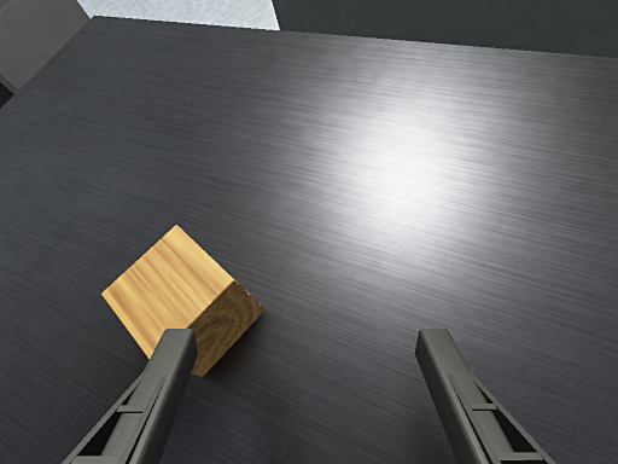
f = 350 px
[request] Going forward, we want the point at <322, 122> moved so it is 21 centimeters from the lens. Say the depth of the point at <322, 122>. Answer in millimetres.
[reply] 212
